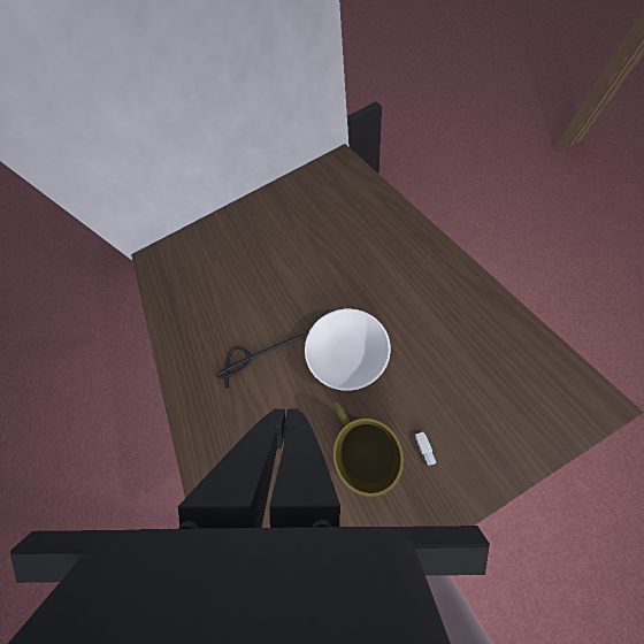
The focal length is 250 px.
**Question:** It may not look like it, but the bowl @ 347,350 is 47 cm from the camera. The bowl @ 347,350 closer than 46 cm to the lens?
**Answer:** No

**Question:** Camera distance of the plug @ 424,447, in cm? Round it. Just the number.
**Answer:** 38

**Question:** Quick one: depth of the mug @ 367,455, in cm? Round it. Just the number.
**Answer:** 39

